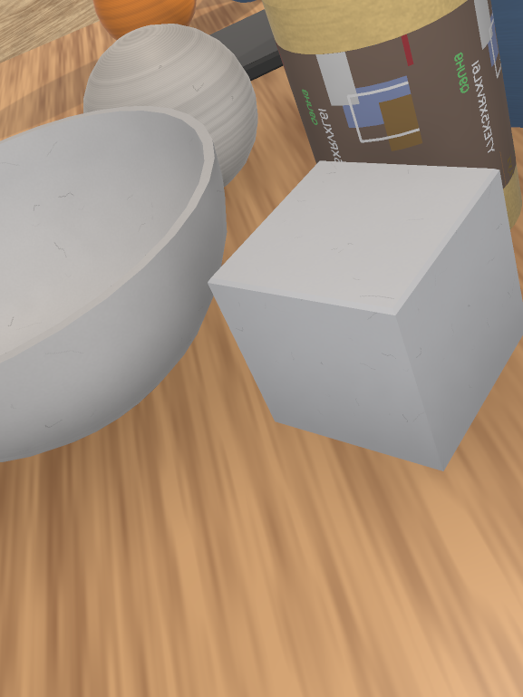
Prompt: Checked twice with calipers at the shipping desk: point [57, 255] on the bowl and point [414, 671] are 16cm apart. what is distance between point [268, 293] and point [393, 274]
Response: 2.3cm

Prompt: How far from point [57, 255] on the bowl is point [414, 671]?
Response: 16cm

